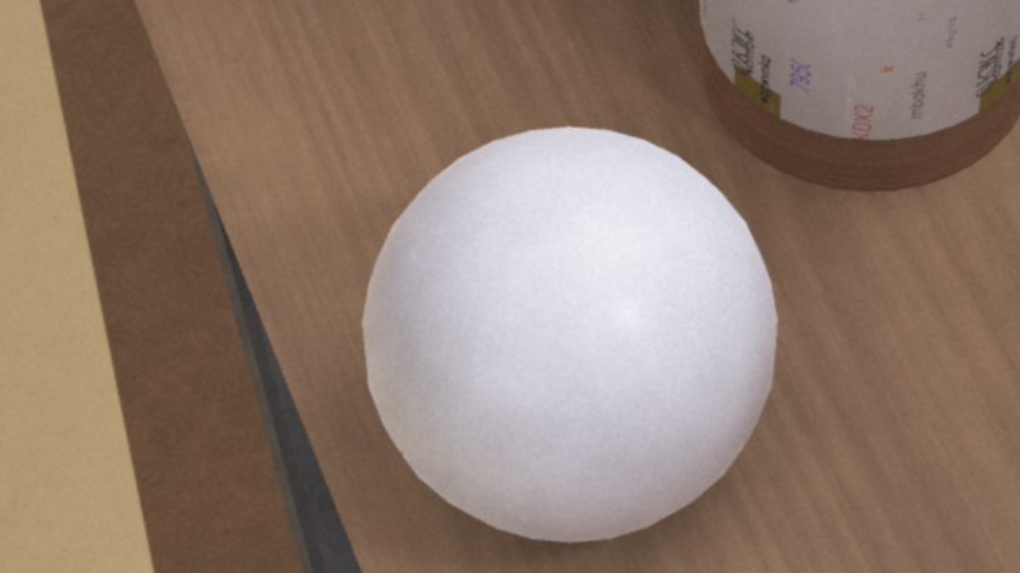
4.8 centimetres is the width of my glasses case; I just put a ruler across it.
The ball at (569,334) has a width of 6.5 centimetres.
